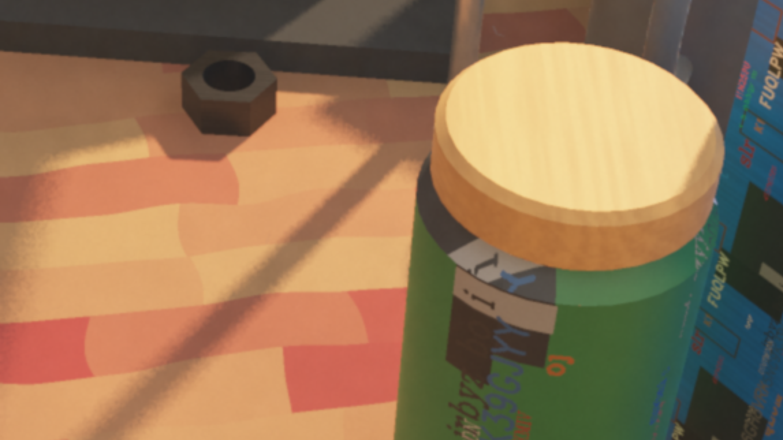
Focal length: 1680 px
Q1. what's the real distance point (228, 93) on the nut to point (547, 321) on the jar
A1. about 21.7 cm

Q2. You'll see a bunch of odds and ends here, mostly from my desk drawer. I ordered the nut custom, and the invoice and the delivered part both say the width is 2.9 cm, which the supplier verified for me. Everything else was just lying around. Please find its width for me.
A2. 2.9 cm

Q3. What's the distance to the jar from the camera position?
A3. about 32.4 cm

